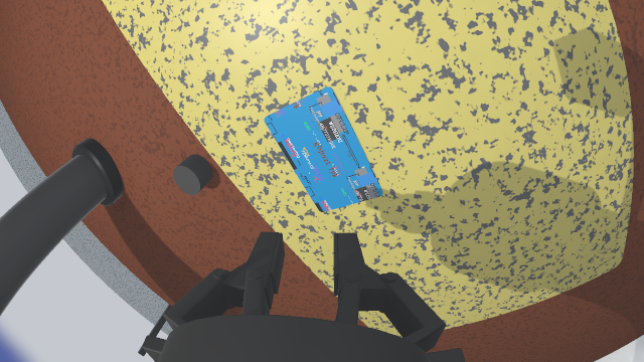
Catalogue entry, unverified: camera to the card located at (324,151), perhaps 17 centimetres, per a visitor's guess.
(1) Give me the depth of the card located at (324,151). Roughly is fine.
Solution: 19 centimetres.
